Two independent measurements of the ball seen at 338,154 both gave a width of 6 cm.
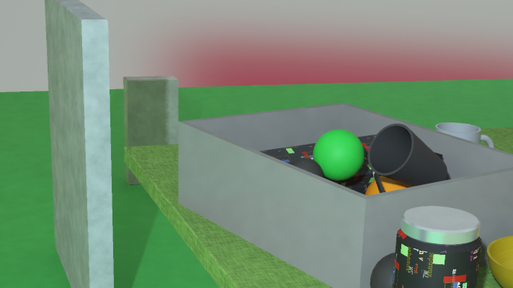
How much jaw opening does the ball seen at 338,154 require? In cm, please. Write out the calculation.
True size ≈ 6.0 cm (from the question)
There's nothing to calculate: the width is 6.0 cm.
